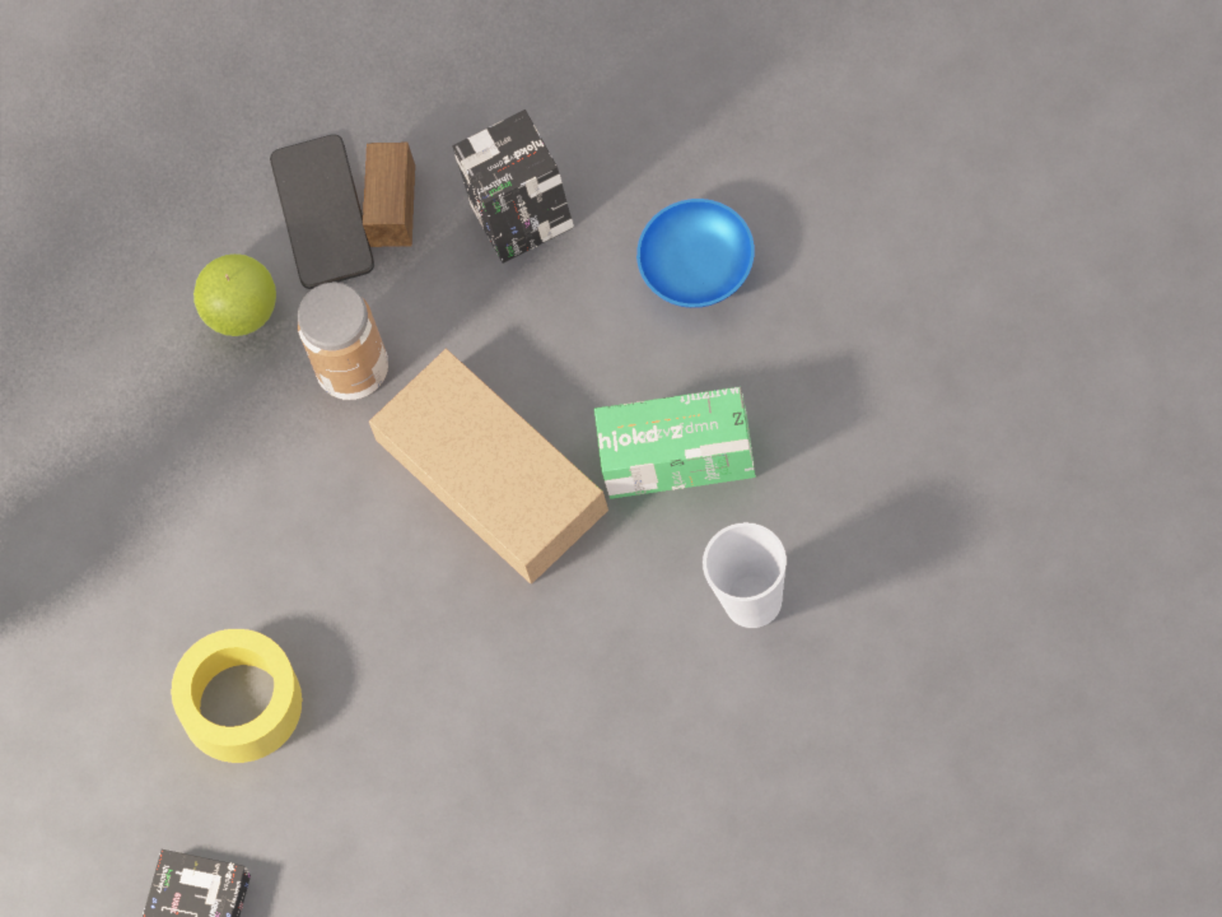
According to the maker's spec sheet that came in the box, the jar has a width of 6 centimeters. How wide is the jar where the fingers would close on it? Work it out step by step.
True span = 6.0 cm (given)
There's nothing to calculate: the width is 6.0 cm.
